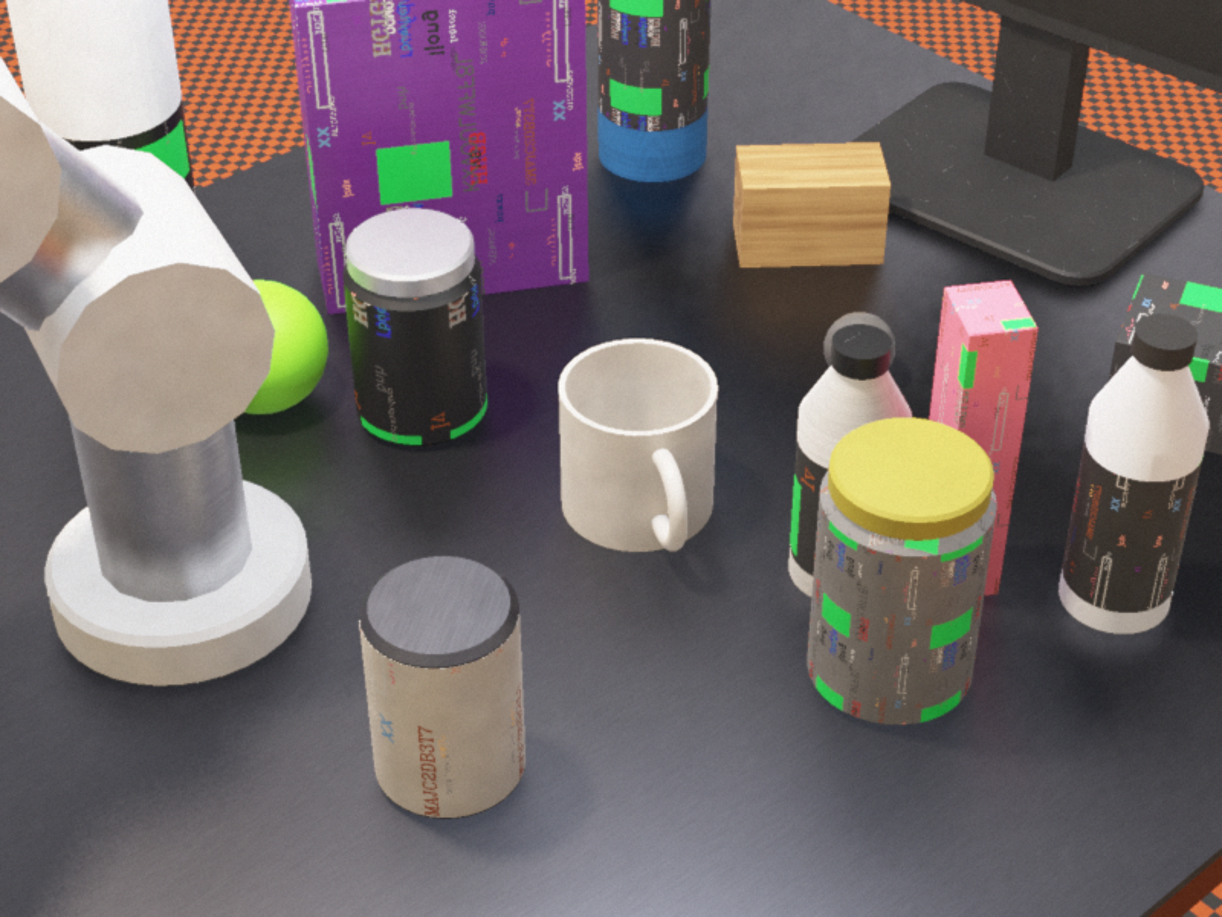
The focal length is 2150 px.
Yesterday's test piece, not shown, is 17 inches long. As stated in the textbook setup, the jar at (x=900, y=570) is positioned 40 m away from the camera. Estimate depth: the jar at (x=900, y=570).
About 39.7 inches, going by the photo. Is 40 m a typo?
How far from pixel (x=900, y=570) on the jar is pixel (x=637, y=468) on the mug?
7.5 inches
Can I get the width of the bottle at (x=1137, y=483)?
2.3 inches
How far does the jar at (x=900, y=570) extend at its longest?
6.1 inches
